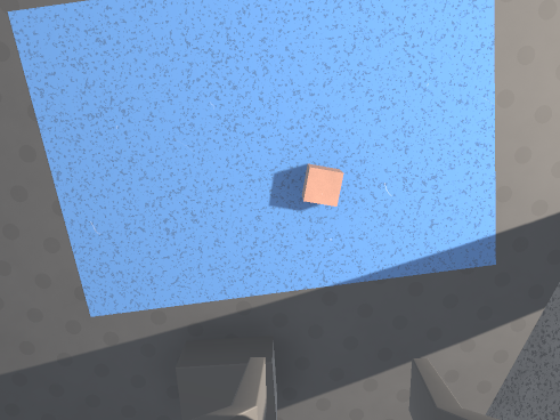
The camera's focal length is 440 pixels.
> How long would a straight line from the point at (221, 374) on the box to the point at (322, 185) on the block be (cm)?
17.5 centimetres
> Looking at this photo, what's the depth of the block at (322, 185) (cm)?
34 centimetres
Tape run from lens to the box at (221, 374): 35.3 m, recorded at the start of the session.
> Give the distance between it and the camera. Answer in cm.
It looks closer to 35.3 centimetres, so I'd double-check that 35.3 m.
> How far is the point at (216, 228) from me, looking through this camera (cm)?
37.5 centimetres
